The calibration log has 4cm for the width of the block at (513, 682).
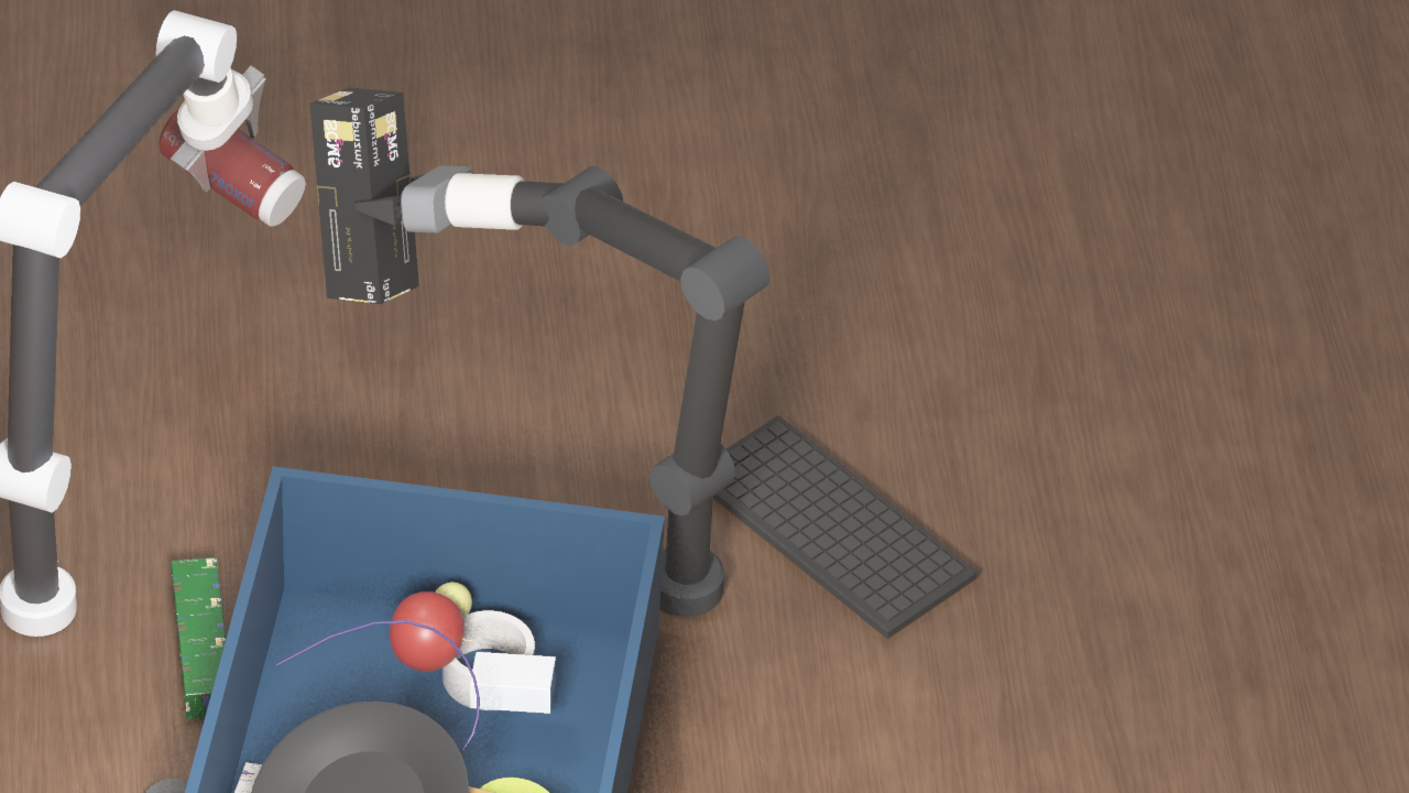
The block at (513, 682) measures 4cm across.
